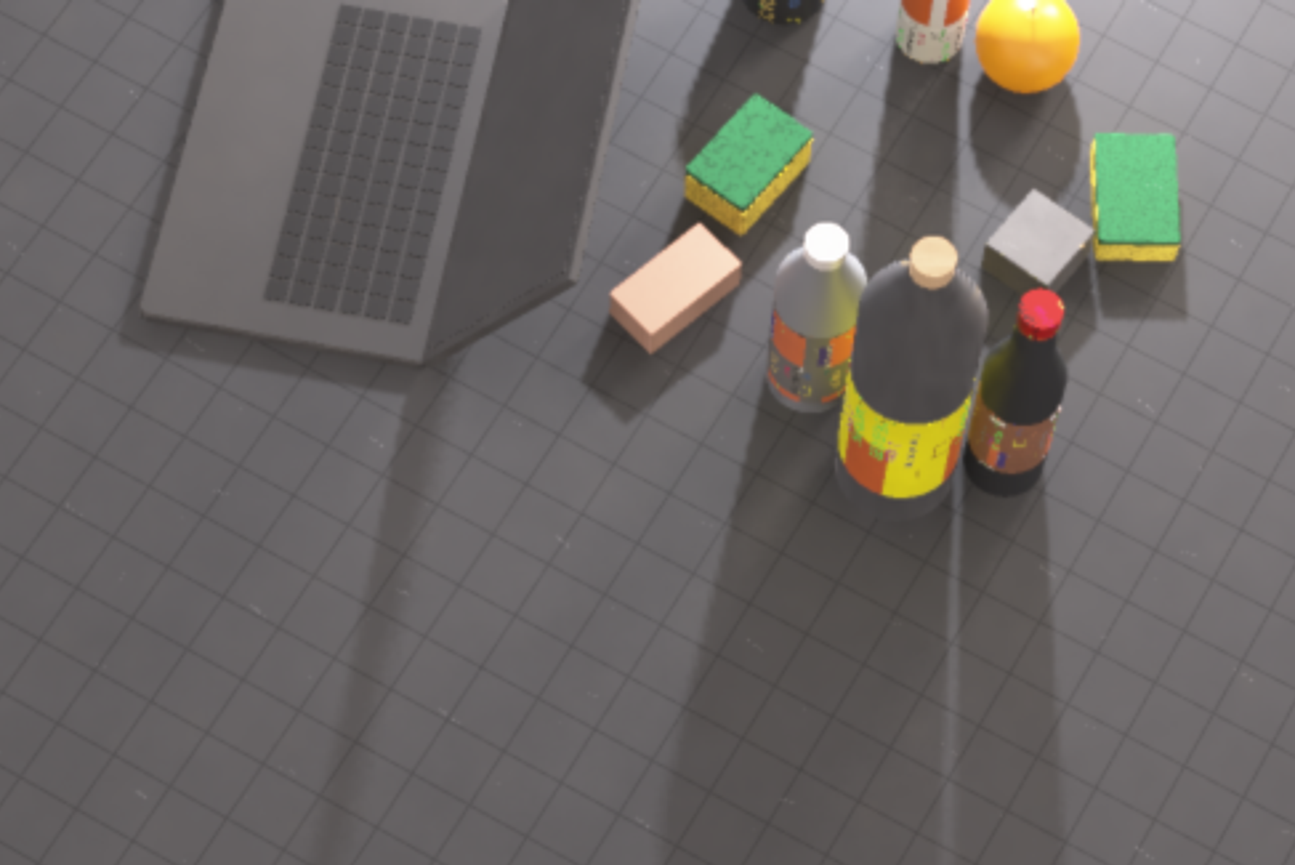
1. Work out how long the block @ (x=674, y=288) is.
0.1 meters
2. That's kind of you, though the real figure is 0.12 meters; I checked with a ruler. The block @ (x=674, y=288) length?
0.12 meters
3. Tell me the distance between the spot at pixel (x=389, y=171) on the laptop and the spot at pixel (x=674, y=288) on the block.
0.3 meters
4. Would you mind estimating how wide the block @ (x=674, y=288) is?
0.07 meters
